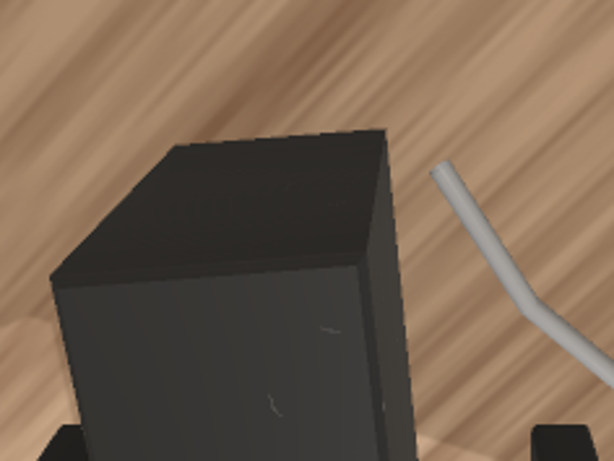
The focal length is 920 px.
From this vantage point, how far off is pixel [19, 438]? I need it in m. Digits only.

0.213

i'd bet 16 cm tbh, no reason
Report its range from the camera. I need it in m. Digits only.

0.213

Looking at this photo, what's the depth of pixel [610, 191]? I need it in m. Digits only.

0.177

